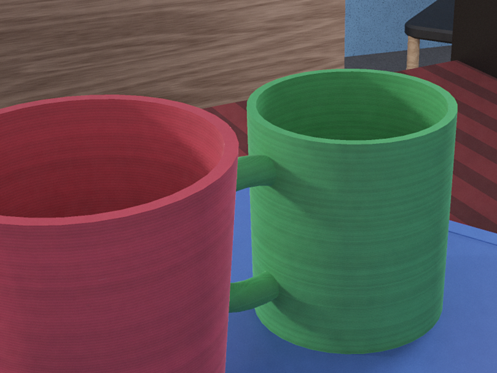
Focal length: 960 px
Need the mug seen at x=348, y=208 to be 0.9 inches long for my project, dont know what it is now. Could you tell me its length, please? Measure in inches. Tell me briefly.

Around 4 inches long.

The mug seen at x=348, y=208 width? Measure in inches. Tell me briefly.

Maybe 2.6 inches.

